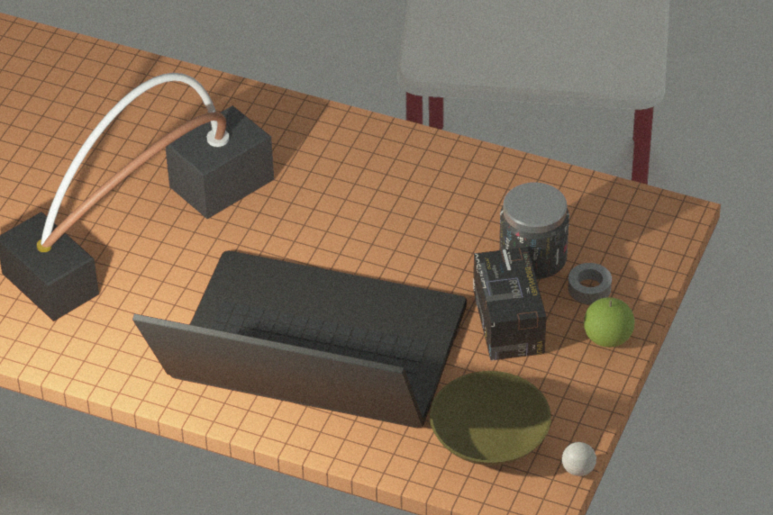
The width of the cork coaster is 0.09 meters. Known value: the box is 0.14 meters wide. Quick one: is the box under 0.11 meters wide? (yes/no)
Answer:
no
